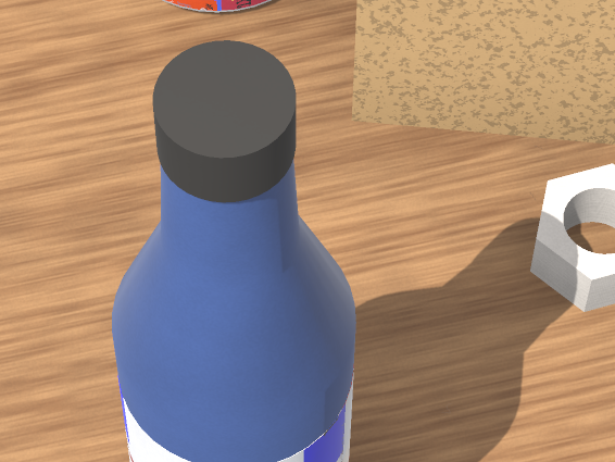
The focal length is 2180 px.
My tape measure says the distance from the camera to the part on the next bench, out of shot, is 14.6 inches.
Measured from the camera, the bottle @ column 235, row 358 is 19.8 inches away.
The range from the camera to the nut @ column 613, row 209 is 27.7 inches.
